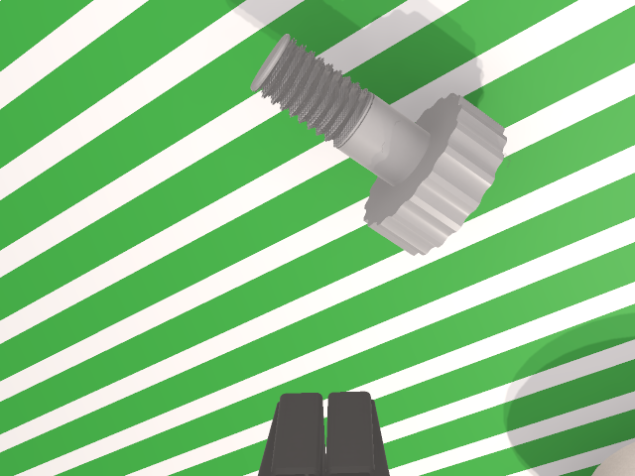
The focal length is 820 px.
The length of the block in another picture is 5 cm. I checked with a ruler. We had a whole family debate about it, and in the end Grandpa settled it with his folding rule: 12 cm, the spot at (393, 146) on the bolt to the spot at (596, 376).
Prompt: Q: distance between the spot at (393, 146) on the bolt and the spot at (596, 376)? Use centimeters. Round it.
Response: 12 cm

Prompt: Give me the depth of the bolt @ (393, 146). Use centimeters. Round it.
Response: ~19 cm

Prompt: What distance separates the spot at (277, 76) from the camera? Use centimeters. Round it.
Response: ~19 cm

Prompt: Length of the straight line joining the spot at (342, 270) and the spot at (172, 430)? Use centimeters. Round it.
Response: ~11 cm

